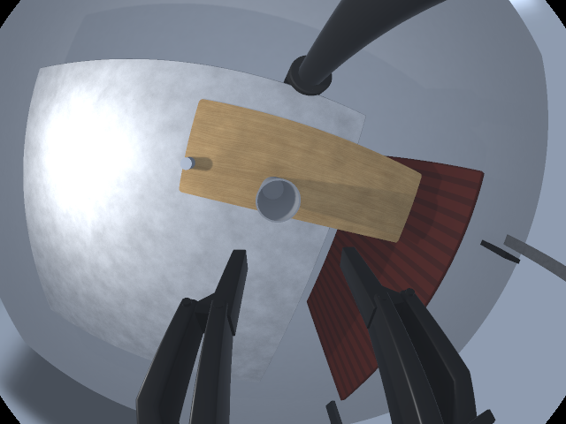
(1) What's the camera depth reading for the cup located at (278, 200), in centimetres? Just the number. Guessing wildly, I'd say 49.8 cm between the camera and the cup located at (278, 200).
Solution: 43
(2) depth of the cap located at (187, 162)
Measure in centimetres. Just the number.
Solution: 37.6
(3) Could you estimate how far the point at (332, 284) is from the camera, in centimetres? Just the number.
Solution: 107.8
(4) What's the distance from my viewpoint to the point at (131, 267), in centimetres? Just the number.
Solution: 44.9
